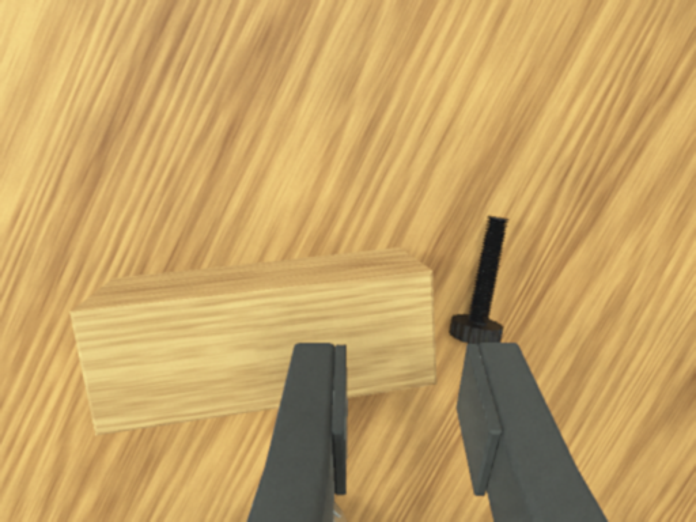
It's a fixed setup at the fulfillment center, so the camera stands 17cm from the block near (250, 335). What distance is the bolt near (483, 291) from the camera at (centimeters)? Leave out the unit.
21.8

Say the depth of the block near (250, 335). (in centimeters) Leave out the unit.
17

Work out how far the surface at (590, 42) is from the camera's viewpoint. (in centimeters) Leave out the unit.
21.8

